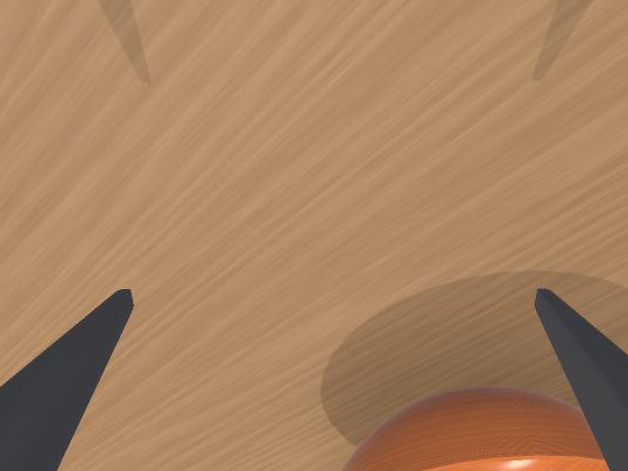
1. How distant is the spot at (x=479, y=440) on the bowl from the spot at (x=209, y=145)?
The distance is about 13.4 cm.
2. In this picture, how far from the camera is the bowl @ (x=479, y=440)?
18.6 cm.
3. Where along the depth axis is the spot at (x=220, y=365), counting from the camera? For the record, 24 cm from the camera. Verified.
The camera is 24 cm from the spot at (x=220, y=365).
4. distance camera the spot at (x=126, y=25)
The camera is 13.9 cm from the spot at (x=126, y=25).
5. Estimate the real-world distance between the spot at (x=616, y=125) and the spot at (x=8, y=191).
Straight line: 18.9 cm.
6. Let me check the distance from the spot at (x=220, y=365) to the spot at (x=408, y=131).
13.8 cm
